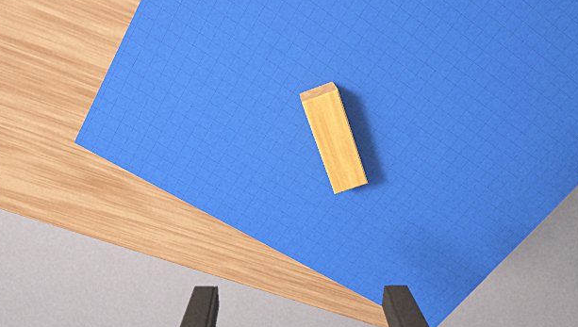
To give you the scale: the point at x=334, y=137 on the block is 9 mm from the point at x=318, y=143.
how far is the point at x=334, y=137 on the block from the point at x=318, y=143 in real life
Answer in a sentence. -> As the crow flies, the point at x=334, y=137 on the block to the point at x=318, y=143 is 9 mm.
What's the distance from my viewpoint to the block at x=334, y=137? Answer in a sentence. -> The distance from the camera to the block at x=334, y=137 is 215 mm.
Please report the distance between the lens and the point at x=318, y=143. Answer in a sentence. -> The camera is separated from the point at x=318, y=143 by 216 mm.
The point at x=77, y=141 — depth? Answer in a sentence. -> The distance from the camera to the point at x=77, y=141 is 234 mm.
